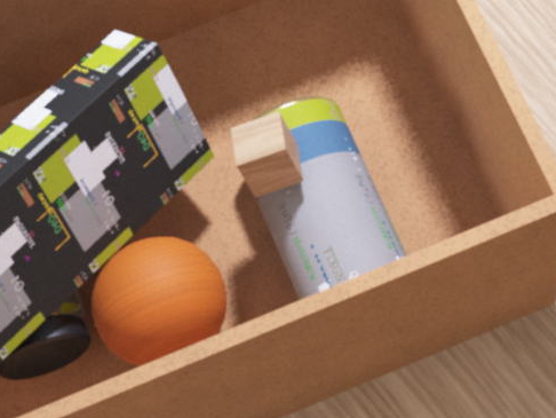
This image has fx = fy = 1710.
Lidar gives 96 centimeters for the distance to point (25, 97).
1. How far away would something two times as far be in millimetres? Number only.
1920
